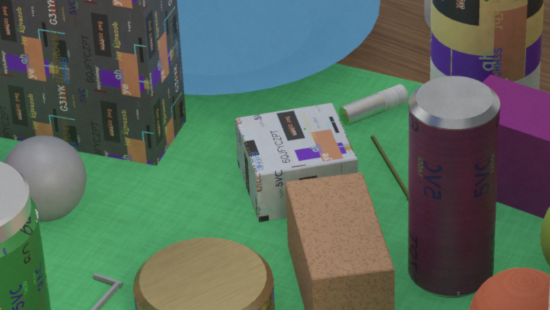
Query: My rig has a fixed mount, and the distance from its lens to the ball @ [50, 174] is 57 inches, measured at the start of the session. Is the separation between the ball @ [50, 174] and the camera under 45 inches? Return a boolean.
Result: false
